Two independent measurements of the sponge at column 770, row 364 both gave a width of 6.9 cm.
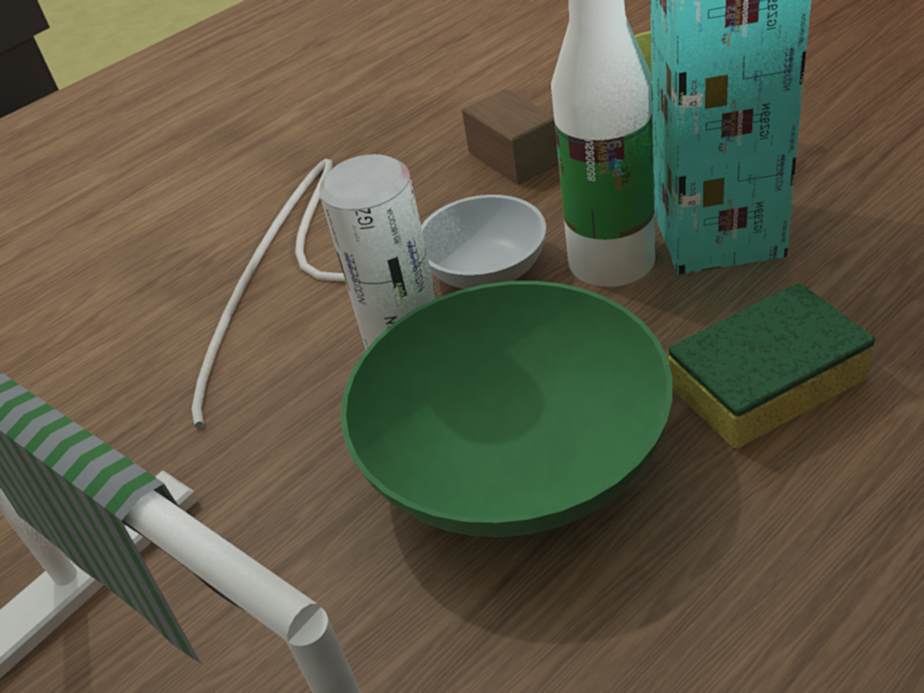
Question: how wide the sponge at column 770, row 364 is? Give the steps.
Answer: Actual span ~ 6.9 cm (given)
No estimate is needed, so the answer is 6.9 cm.
